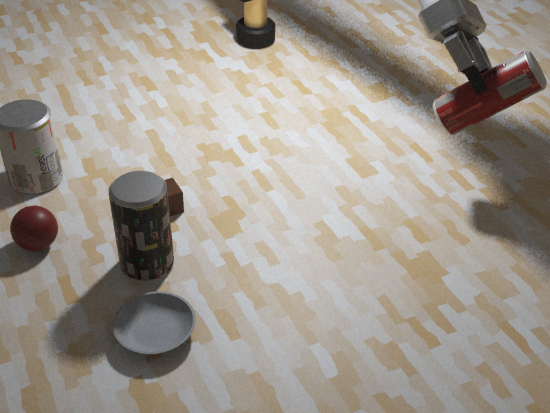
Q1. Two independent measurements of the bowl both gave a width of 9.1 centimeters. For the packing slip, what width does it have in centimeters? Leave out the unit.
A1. 9.1

